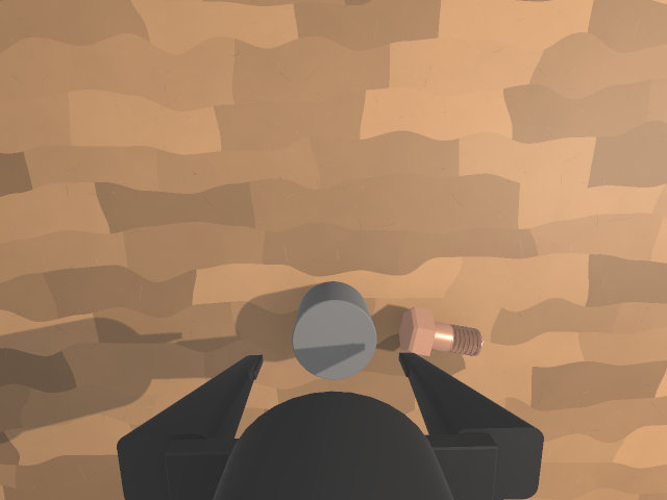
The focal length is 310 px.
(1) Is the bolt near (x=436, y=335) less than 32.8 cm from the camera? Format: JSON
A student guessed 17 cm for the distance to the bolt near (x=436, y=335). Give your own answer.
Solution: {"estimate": true}
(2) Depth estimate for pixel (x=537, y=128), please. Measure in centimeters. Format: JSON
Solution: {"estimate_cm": 21.3}
